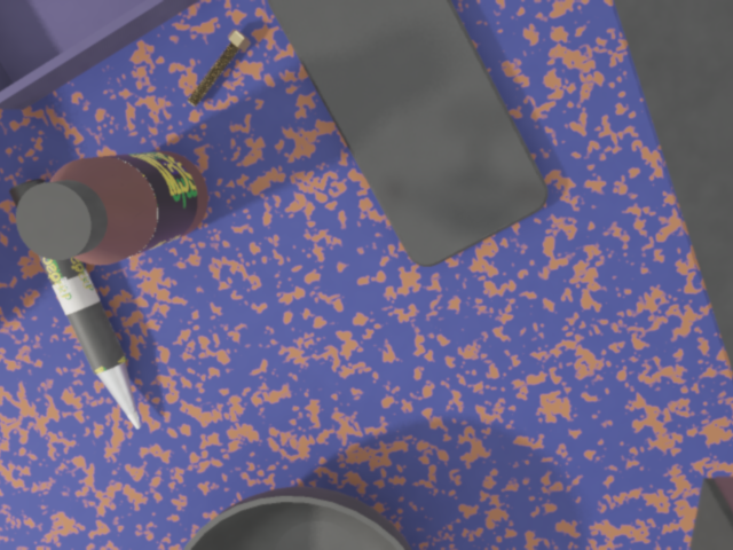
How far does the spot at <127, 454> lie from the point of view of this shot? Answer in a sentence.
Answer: That's 16.9 in.
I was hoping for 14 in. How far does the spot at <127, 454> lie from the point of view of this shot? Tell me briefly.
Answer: Around 16.9 in.
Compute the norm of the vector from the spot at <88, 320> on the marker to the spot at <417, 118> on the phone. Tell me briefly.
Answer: Around 7.8 in, point to point.
